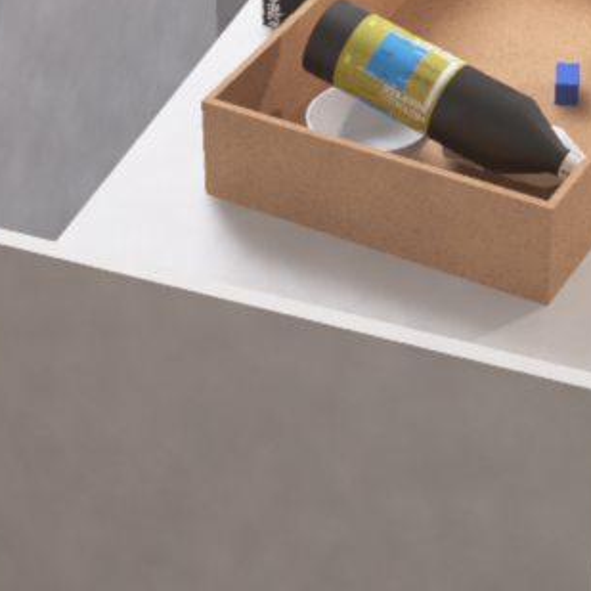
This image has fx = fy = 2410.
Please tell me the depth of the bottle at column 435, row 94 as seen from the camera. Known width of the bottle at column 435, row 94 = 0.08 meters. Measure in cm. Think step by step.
Real span: about 8.0 cm (from the question)
Endpoints: (425, 134), (464, 62)
Span in the image = sqrt((464 - 425)^2 + (134 - 62)^2) = 82 px
Depth = focal length * real span / span in the image = 2410 * 8.0 / 82 = 235.1 cm
